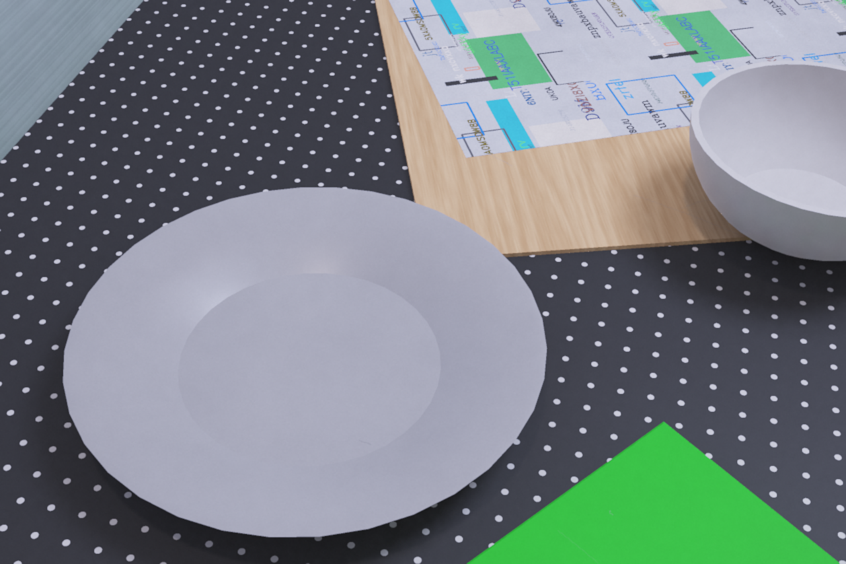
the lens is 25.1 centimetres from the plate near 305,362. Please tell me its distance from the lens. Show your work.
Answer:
Depth: about 25.1 cm (your figure)
Answer: 25.1 cm
